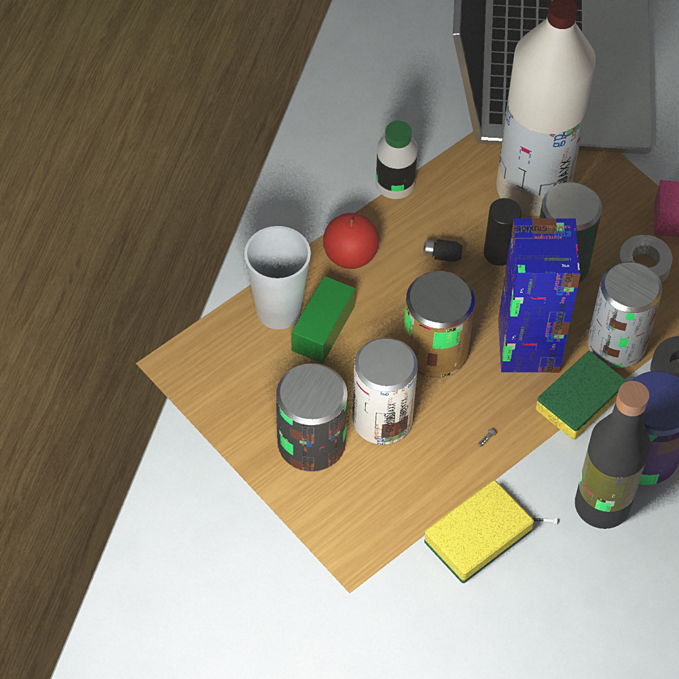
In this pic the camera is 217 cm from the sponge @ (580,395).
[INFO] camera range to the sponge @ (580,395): 217 cm
